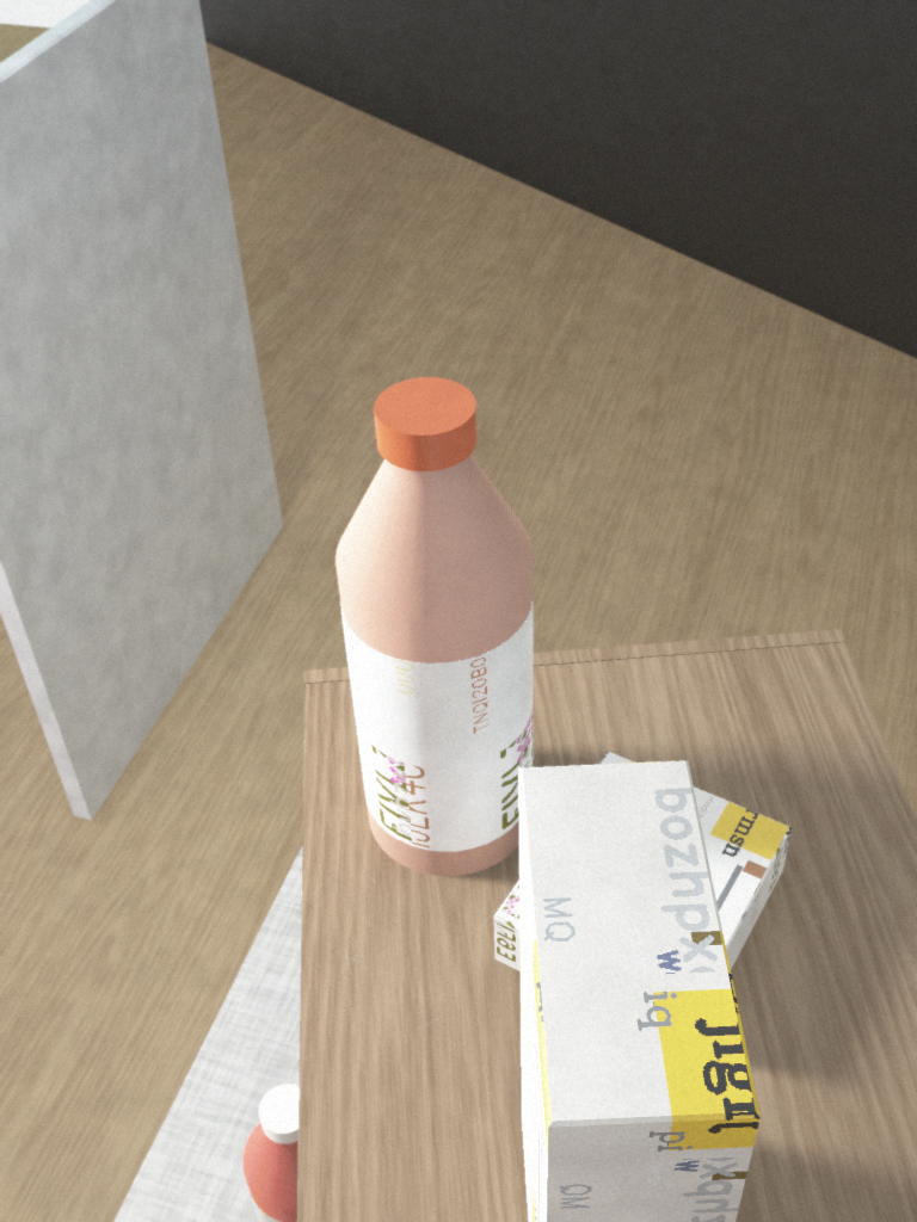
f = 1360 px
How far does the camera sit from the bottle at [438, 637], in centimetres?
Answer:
42.2
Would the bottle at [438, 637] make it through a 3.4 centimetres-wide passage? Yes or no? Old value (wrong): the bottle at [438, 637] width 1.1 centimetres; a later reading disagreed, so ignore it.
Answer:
No
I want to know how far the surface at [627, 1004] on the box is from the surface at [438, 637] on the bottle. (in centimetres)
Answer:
17.2
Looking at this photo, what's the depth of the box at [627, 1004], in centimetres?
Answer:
26.9
